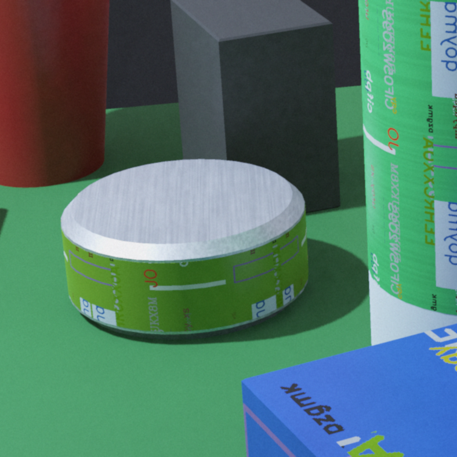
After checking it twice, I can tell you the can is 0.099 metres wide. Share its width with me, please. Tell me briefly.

0.099 metres wide.

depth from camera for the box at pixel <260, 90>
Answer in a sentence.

The depth is 0.767 metres.

